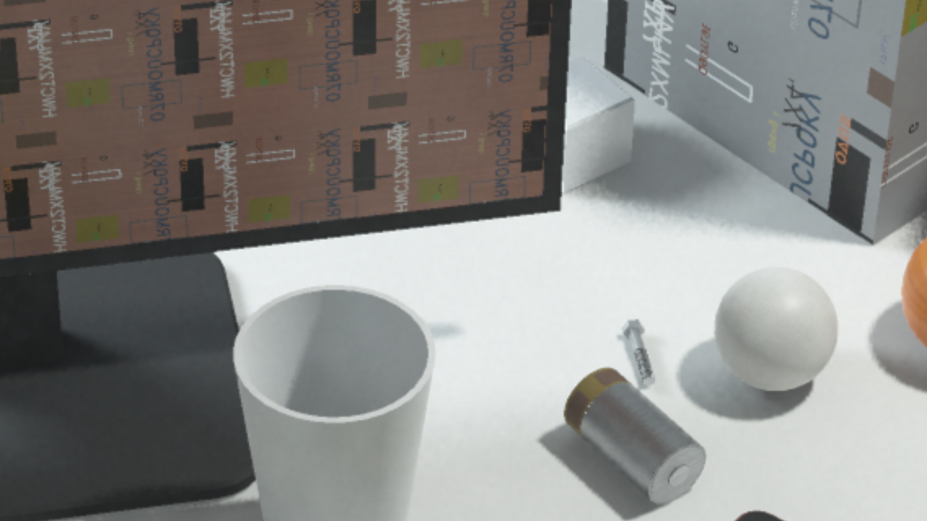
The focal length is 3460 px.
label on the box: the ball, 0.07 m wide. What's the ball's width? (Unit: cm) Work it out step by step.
Physical size = 7.0 cm (given)
There's nothing to calculate: the width is 7.0 cm.
